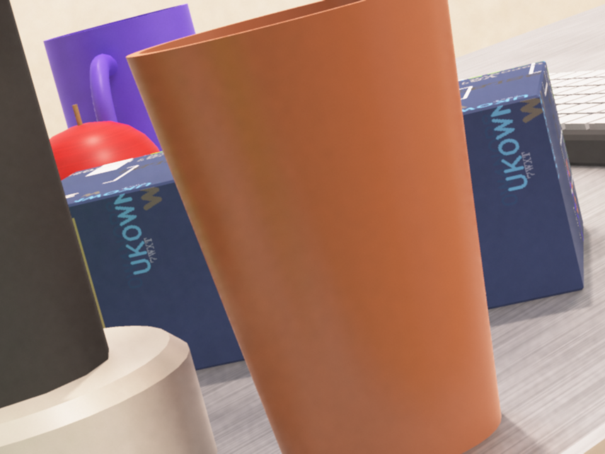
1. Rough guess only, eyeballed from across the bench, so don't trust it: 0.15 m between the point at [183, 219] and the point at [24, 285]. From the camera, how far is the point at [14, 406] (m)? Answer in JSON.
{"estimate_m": 0.376}
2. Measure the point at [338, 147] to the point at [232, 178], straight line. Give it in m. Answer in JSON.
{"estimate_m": 0.025}
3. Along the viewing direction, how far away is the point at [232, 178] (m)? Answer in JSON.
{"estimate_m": 0.355}
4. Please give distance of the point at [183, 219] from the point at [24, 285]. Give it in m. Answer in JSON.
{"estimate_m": 0.132}
